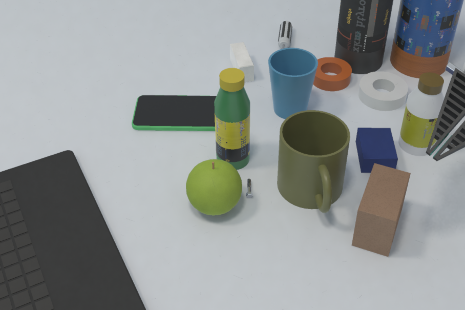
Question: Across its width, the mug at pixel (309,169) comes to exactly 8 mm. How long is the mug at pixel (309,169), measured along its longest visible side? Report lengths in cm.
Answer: My estimate is 12 centimeters.

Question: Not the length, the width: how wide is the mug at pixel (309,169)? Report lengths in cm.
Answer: I think there's been a mix-up: it looks like 8 centimeters, not 8 mm.

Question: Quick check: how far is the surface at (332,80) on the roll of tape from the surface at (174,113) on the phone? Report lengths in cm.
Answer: approx 24 centimeters

